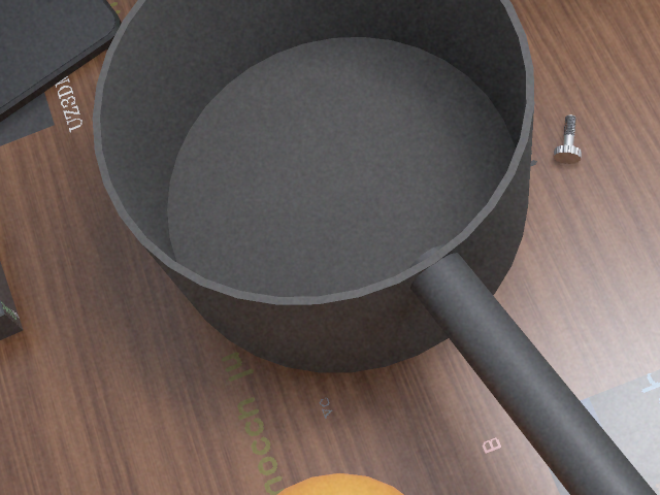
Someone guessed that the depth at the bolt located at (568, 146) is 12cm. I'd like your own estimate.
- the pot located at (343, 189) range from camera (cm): 57.4
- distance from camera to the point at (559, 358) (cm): 53.5
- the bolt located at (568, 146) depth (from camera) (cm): 55.7
